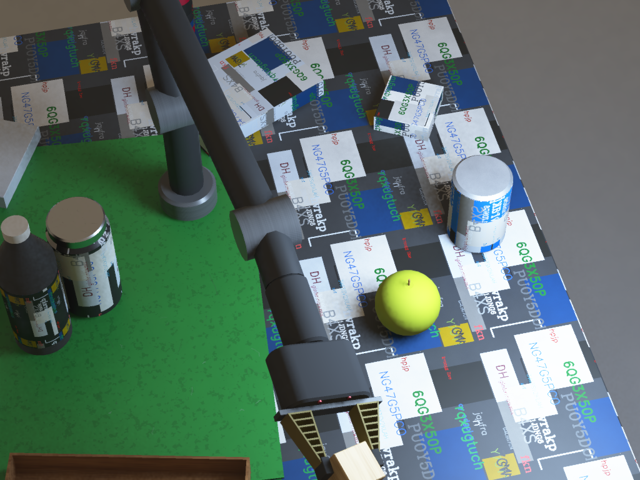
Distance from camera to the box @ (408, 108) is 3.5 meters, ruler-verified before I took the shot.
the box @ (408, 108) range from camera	3.5 meters
